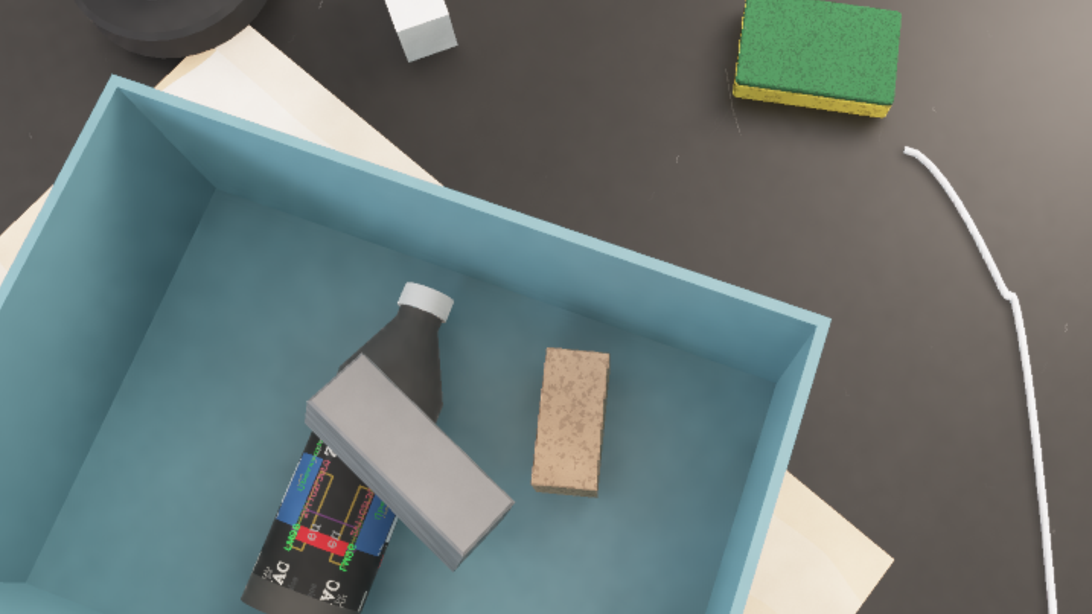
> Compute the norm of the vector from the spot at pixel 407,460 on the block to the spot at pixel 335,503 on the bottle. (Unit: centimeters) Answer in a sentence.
Measured in 3D, the distance from the spot at pixel 407,460 on the block to the spot at pixel 335,503 on the bottle is 6cm.
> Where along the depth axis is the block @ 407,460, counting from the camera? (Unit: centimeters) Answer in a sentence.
The range from the camera to the block @ 407,460 is 64cm.
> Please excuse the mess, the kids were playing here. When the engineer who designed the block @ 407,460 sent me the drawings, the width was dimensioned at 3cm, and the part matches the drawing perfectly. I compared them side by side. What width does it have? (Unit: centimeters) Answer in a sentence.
The physical width of the block @ 407,460 comes out to 3cm.
